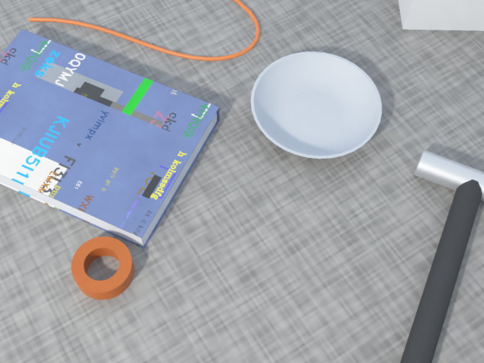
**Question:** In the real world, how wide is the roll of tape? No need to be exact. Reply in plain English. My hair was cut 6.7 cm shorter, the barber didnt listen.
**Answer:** Something like 5 cm.

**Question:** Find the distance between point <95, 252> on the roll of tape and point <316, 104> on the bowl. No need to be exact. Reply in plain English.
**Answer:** Around 28 cm.

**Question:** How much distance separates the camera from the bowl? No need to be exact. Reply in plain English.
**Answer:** It's roughly 71 cm from the lens.

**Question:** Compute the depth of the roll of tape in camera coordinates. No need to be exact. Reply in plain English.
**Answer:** 61 cm or so.

